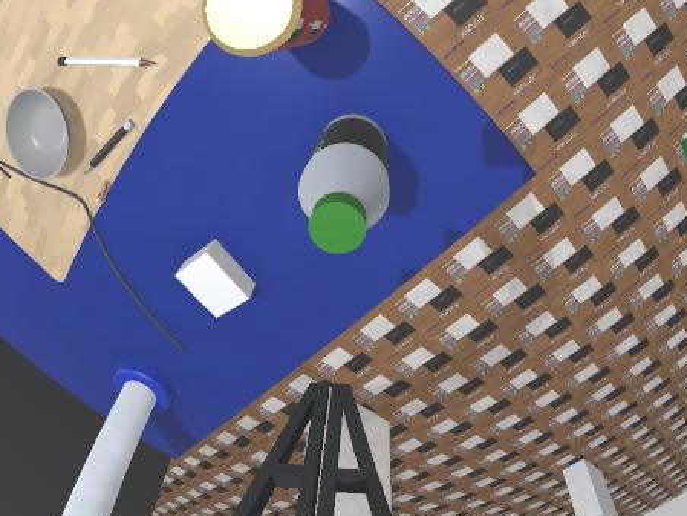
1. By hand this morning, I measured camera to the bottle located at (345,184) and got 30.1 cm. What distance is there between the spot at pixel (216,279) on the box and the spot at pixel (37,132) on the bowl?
approximately 34.9 cm
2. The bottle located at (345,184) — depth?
30.1 cm
